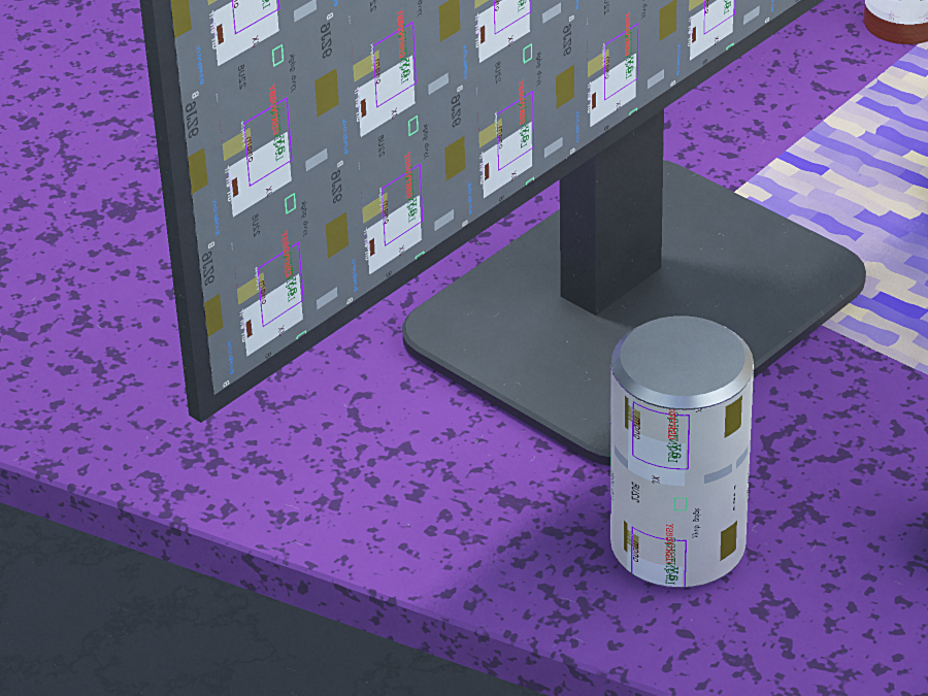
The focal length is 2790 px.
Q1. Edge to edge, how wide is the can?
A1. Approximately 6 cm.

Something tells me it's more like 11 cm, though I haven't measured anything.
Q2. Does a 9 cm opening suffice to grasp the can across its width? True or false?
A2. True.

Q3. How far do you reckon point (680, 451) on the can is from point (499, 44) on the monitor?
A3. Approximately 21 cm.

